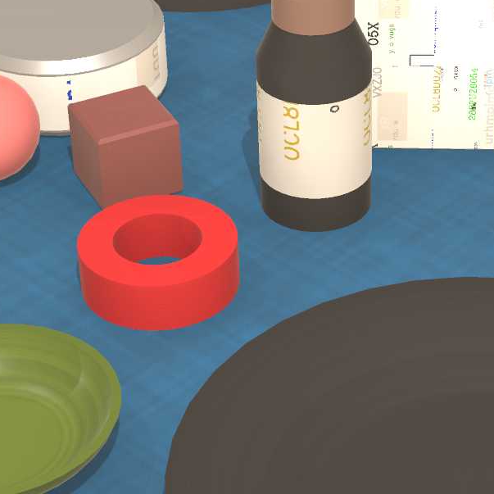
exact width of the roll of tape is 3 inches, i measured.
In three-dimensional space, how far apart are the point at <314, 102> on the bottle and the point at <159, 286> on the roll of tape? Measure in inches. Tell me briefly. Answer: Straight line: 5 inches.
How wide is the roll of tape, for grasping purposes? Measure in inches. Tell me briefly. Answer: From what you told me, 3 inches.
